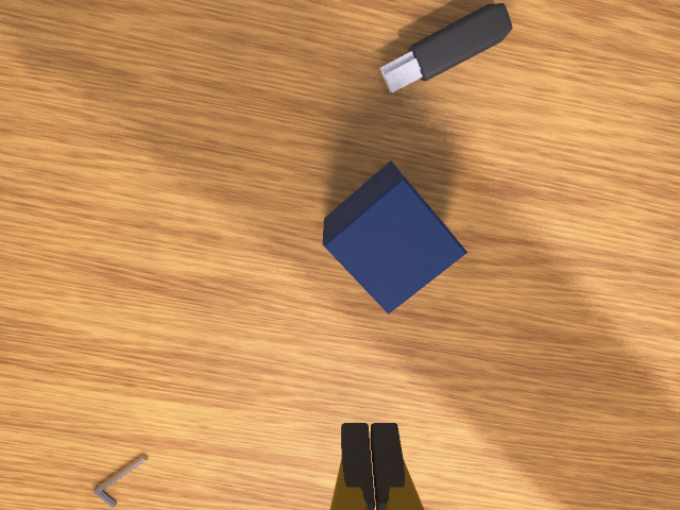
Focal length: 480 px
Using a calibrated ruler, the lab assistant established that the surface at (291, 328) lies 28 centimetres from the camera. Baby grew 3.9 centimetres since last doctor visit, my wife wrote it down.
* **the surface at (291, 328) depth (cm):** 28
